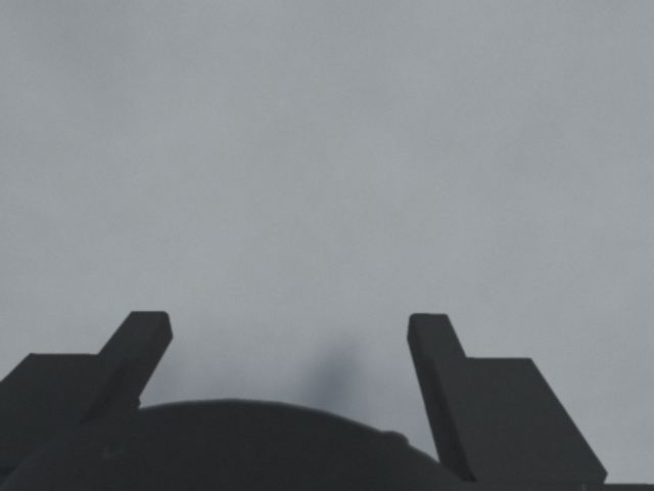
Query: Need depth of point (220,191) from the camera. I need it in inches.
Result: 4.8
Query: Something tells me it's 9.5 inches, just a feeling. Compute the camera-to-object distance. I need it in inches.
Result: 4.8
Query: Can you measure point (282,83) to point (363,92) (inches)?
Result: 0.9
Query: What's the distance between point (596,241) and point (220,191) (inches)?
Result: 5
